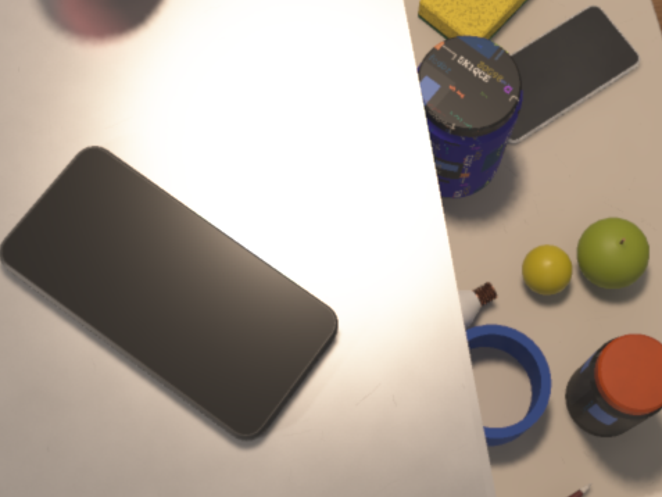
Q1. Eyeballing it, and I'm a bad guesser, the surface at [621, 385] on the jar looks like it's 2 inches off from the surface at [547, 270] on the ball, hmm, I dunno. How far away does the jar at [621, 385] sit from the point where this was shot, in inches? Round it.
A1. 33

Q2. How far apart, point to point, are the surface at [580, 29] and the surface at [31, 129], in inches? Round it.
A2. 25

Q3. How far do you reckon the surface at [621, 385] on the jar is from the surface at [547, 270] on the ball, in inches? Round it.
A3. 6

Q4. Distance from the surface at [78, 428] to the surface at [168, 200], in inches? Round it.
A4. 4

